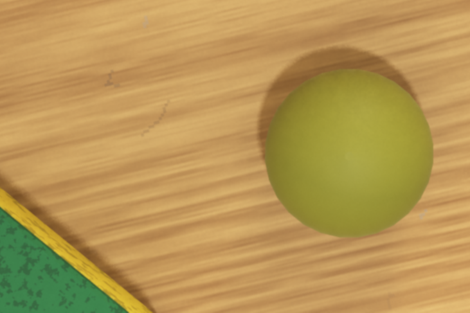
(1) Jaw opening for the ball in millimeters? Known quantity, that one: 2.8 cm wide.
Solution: 28 millimetres
